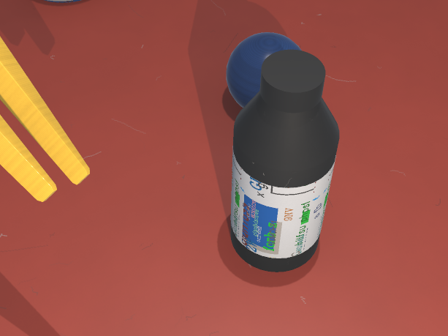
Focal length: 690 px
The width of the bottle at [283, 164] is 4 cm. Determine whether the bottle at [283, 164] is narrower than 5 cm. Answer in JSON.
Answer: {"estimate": true}
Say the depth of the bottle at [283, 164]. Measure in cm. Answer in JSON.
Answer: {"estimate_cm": 26}
